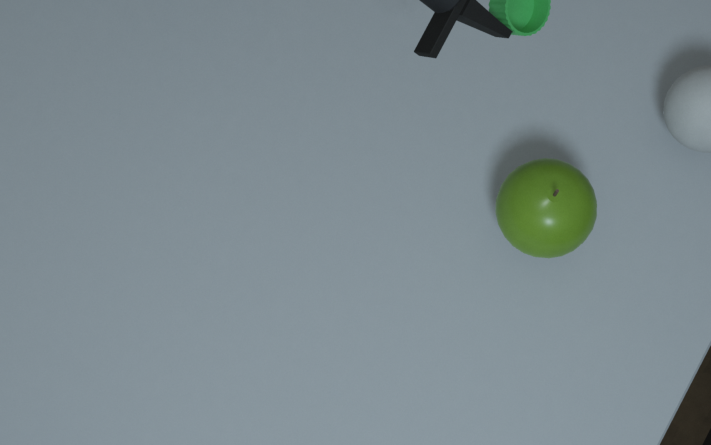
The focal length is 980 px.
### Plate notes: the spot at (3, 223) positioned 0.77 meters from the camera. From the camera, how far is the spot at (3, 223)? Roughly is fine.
Relative to the camera, the spot at (3, 223) sits at a depth of 0.77 meters.

